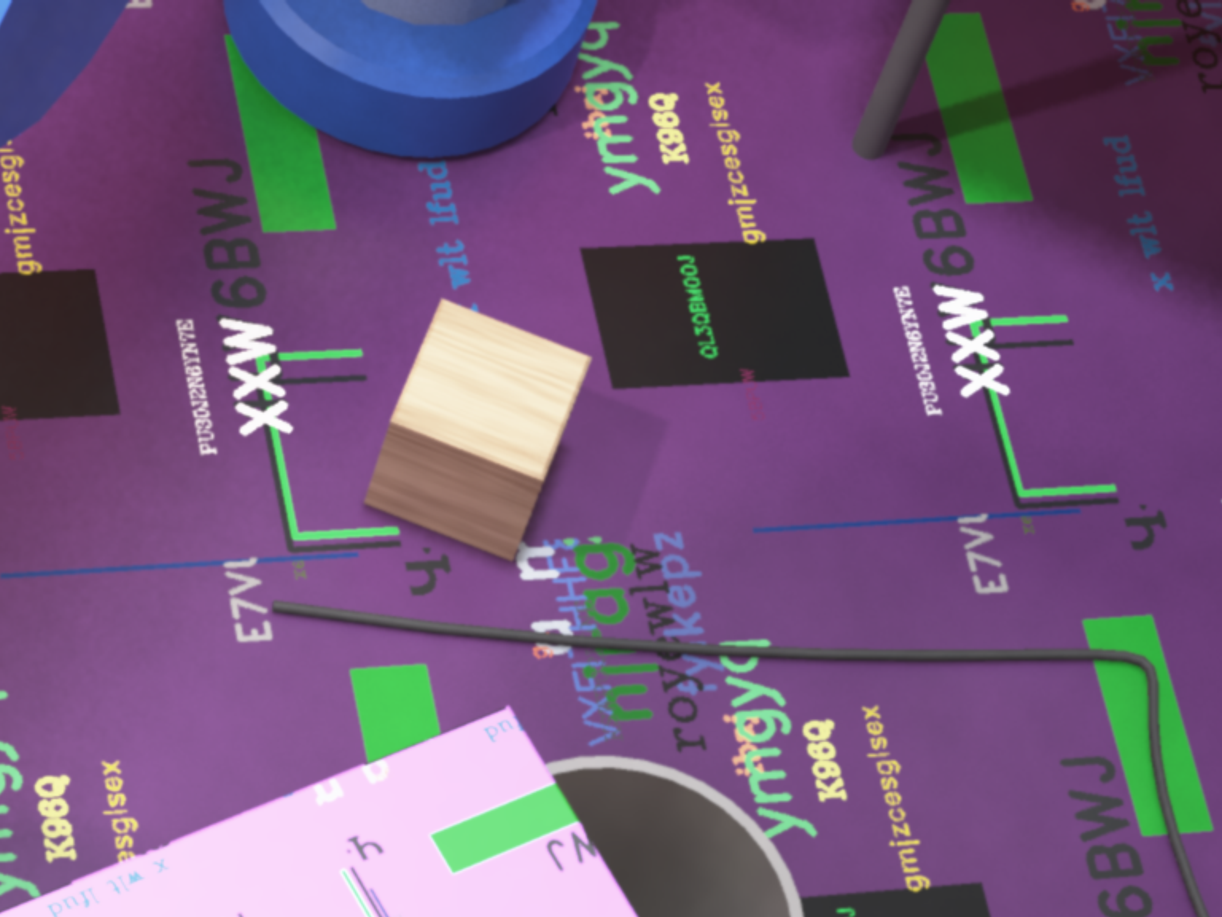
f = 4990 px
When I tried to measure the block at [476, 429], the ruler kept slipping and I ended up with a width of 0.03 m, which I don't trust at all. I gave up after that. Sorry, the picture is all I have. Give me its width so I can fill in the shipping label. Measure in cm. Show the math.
Distance from the camera ≈ 126.9 cm
Endpoints: (400, 400), (551, 459)
Size in pixels = √((551 − 400)² + (459 − 400)²) = 162 px
Actual size = distance from the camera × size in pixels ÷ focal length = 126.9 × 162 ÷ 4990 = 4.1 cm
